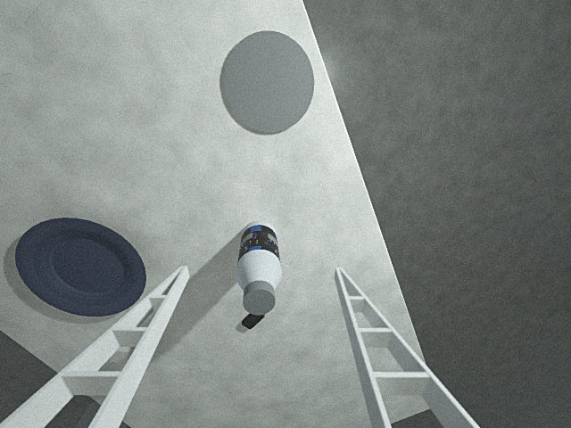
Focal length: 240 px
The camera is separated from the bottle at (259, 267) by 24.2 centimetres.
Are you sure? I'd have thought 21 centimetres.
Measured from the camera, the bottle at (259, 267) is 24.2 centimetres away.
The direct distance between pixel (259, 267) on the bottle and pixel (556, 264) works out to 201.9 centimetres.
